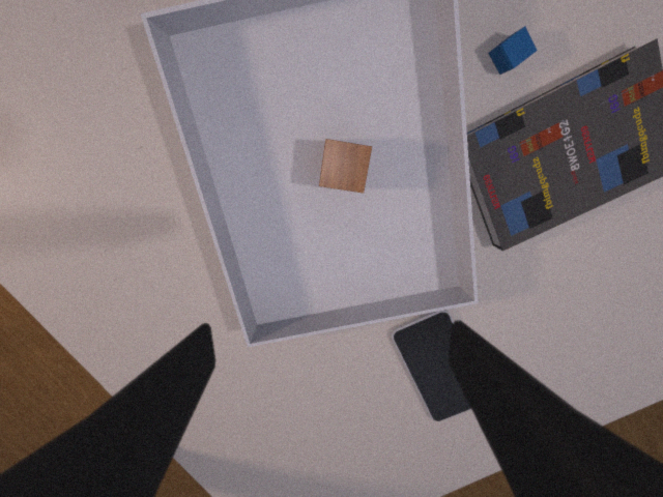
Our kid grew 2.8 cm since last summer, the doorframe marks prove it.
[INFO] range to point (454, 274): 36.5 cm
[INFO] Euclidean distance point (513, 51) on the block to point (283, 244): 28.6 cm
